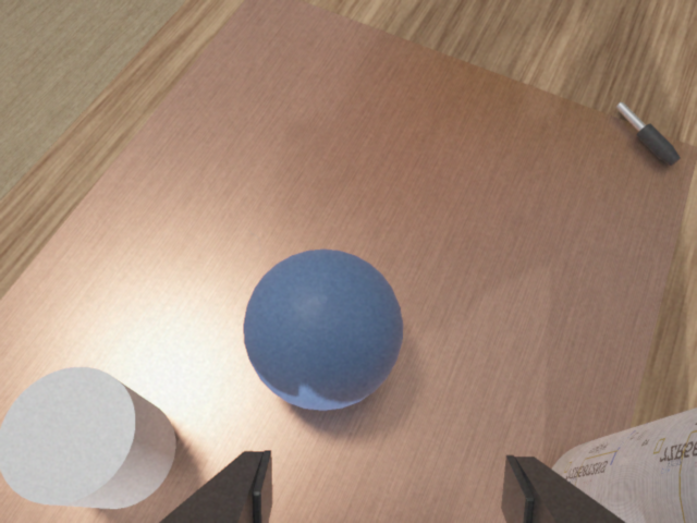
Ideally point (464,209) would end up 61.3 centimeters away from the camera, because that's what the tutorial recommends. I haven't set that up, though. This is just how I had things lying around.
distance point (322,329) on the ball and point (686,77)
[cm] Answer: Approximately 25.4 centimeters.
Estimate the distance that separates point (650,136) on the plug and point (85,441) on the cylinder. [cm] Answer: Approximately 27.1 centimeters.
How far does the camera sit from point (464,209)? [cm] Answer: Approximately 25.4 centimeters.
